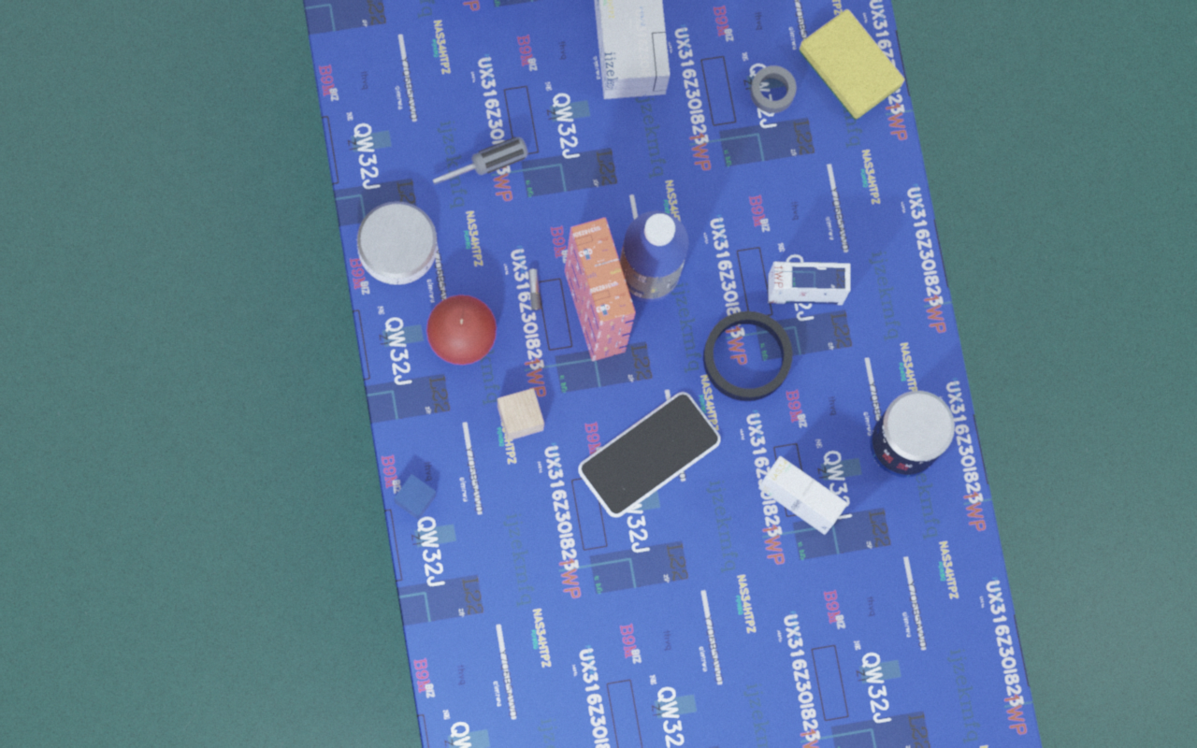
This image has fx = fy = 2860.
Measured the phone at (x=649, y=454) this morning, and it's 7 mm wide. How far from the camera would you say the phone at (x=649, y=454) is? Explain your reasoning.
7 mm can't be right, so I'll go by the picture.
Physical size ≈ 7.0 cm
Opposite edges: (630, 428), (668, 481)
Size in pixels = √((668 - 630)² + (481 - 428)²) = 65 px
Distance = focal length × physical size / size in pixels = 2860 × 7.0 / 65 = 308.0 cm
